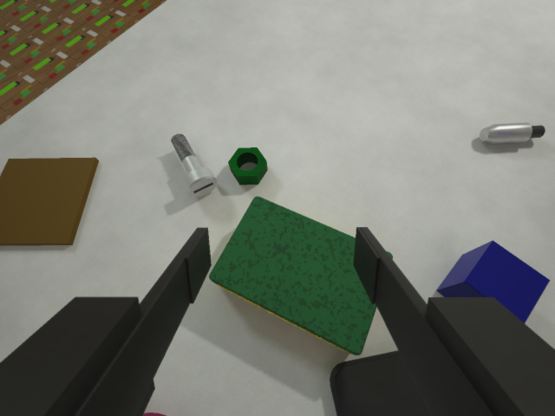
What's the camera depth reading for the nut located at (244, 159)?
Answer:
227 mm
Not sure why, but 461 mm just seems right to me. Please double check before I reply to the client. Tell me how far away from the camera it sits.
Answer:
227 mm
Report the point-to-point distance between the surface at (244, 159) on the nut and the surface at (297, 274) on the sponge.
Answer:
105 mm
